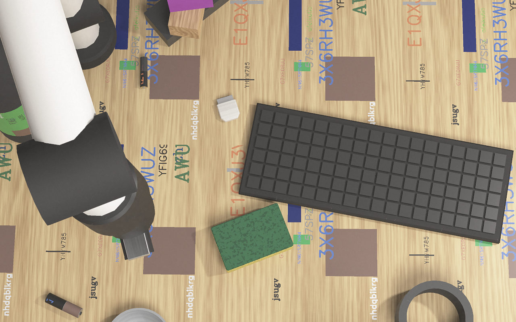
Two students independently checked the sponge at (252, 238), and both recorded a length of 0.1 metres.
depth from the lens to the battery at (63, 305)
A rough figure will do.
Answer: about 1.6 metres
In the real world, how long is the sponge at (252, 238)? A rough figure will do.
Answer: 0.1 metres
